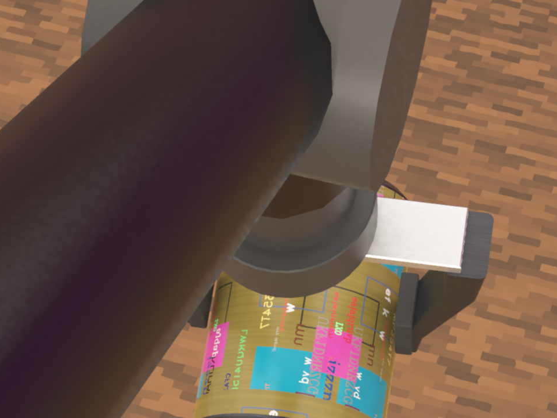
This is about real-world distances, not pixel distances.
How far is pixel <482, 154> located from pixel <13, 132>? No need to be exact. 189 cm
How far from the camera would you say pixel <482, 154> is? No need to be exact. 229 cm
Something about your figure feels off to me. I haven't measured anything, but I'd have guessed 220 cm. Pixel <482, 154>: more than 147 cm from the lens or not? Yes
